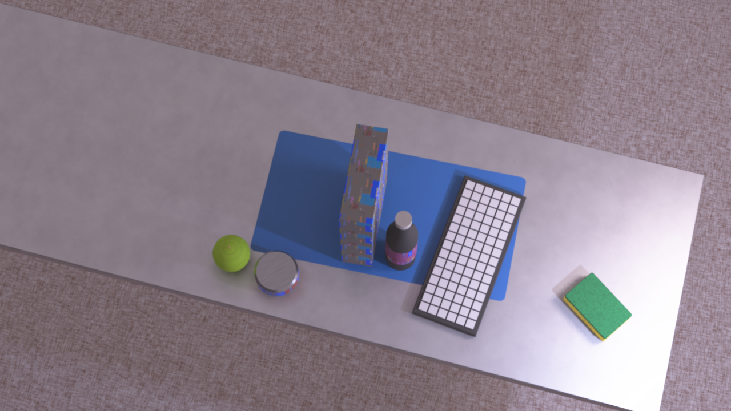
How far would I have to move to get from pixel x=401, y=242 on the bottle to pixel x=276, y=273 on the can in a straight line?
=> Just about 27 cm.
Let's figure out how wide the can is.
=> 8 cm or so.
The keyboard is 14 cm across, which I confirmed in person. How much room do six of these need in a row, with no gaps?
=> Going by the figure you gave, it's 84 cm.
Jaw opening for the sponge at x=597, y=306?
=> 8 cm wide.
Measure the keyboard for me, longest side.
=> 33 cm end to end.
